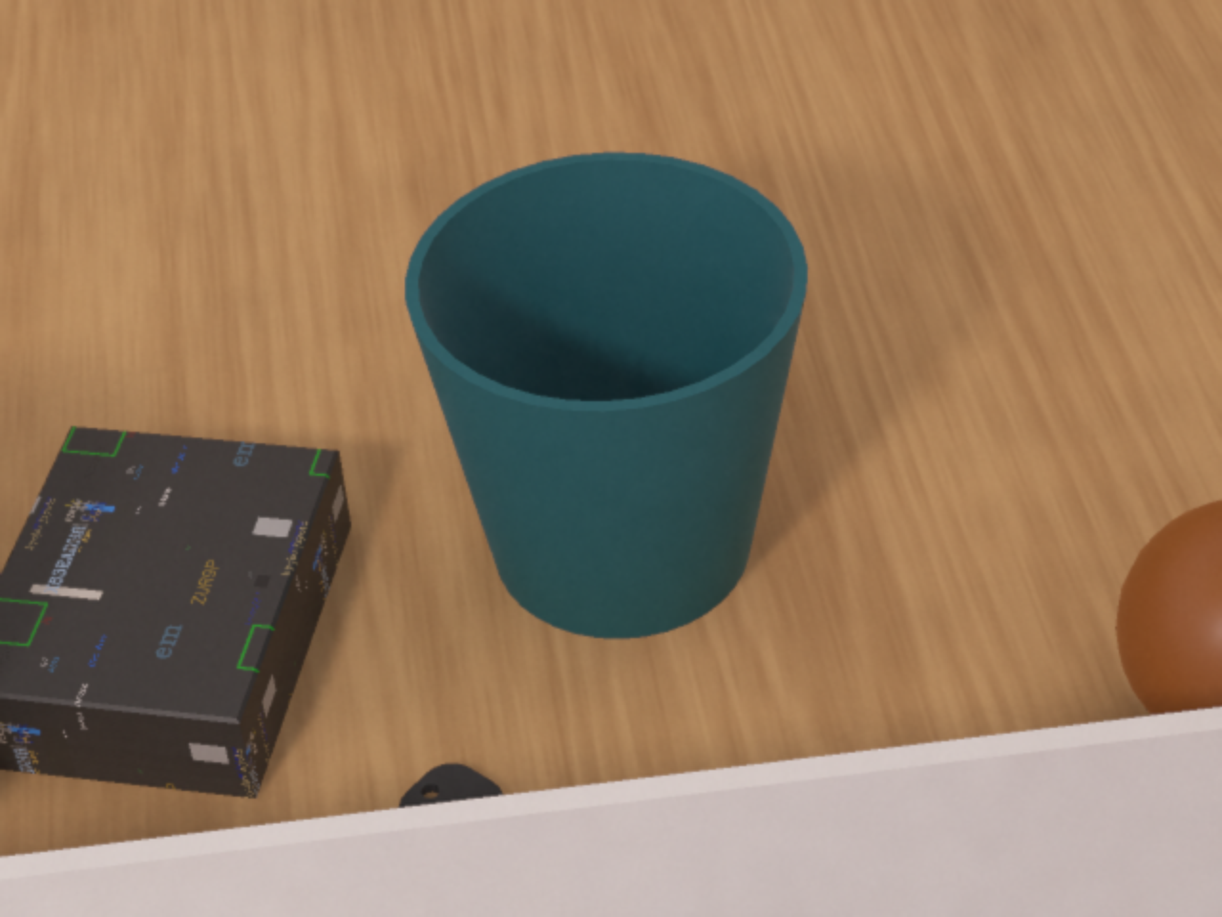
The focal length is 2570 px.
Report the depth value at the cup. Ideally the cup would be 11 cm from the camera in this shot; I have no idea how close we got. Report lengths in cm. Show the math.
Real span ≈ 8.1 cm
Endpoints: (454, 447), (797, 328)
Span in pixels = √((797 − 454)² + (447 − 328)²) = 363 px
Distance = focal length × real span ÷ span in pixels = 2570 × 8.1 ÷ 363 = 57.3 cm
